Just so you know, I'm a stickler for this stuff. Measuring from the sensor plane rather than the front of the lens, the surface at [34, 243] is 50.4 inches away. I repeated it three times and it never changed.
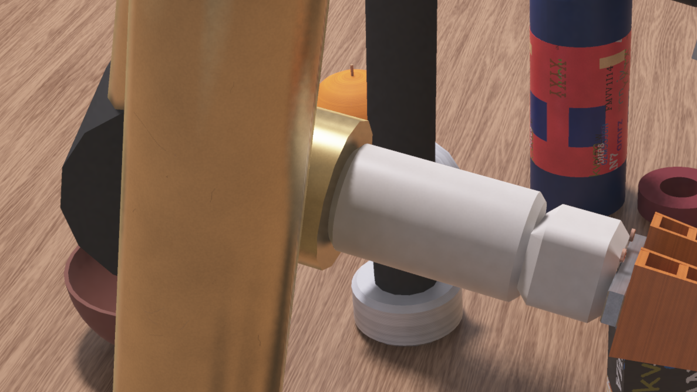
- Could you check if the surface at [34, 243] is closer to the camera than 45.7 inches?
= No
